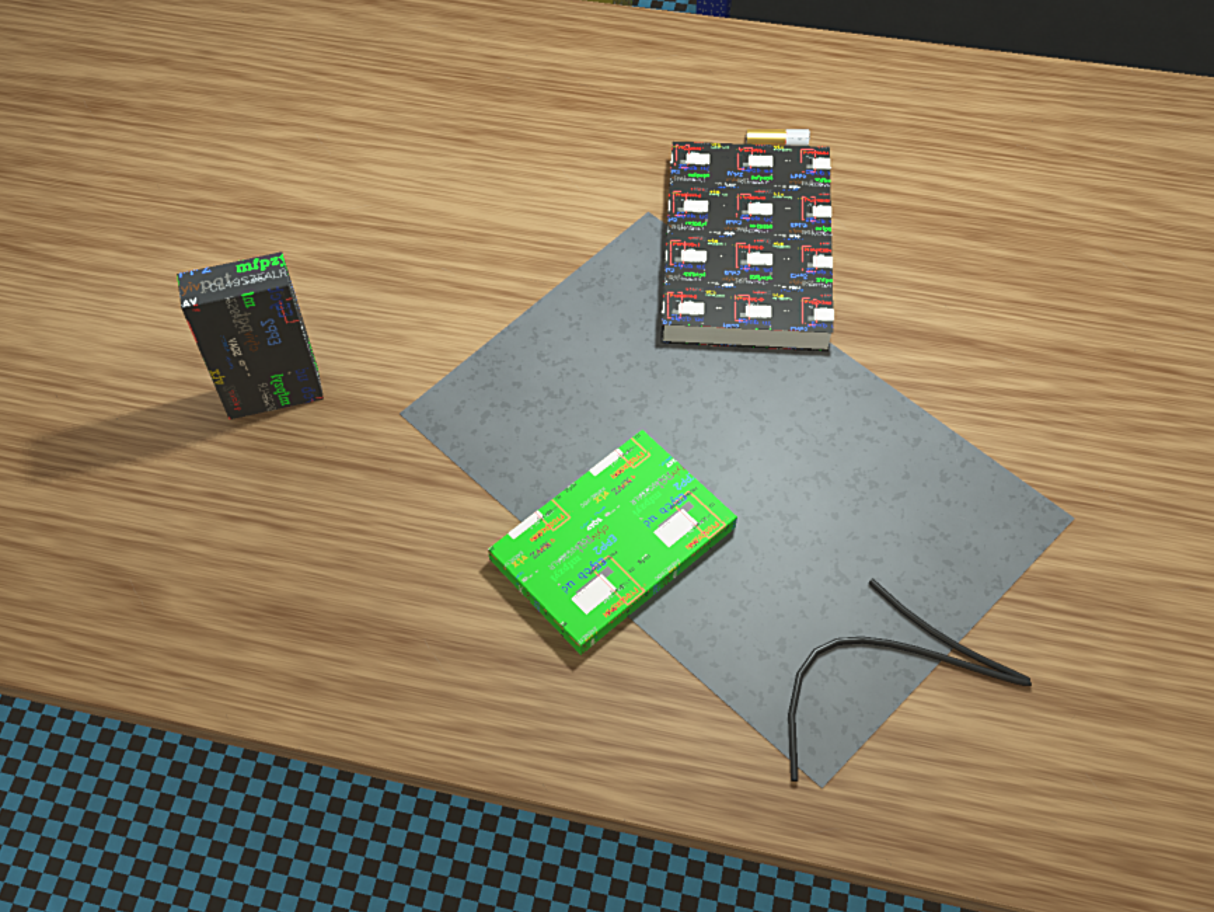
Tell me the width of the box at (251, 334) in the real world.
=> 0.1 m
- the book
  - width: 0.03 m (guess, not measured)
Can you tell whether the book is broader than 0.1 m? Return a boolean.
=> True
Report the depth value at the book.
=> 1.34 m
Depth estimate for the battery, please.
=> 1.43 m
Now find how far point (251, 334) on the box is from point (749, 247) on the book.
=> 0.5 m
